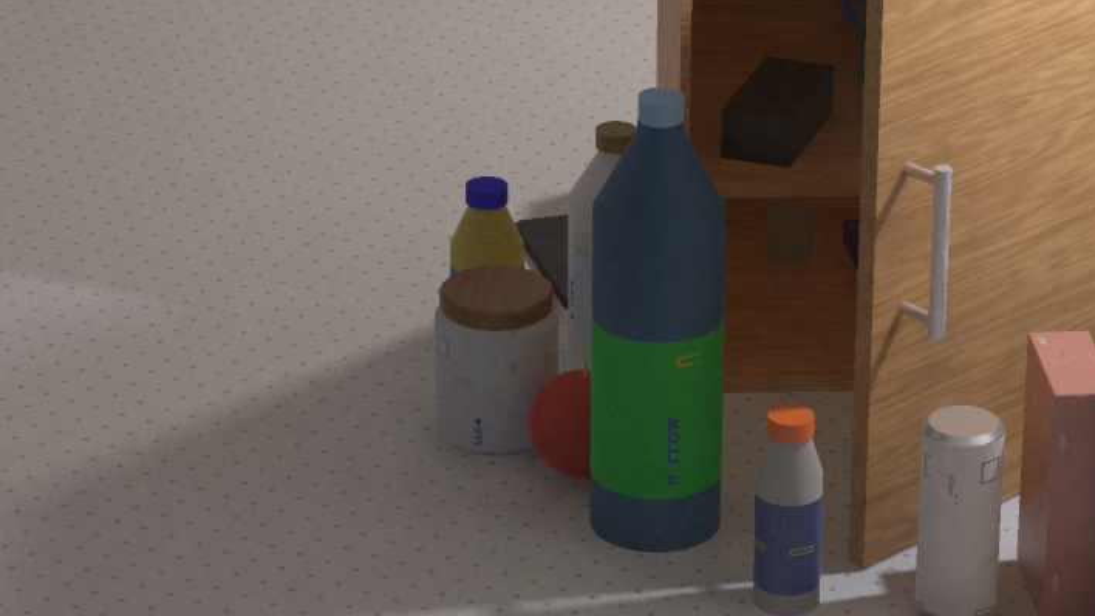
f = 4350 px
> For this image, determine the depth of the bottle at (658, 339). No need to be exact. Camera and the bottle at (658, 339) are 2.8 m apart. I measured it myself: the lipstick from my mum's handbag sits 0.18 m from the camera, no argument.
2.8 m.
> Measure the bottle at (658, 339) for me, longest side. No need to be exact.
0.3 m.
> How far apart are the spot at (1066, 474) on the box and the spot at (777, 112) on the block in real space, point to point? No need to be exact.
0.4 m.
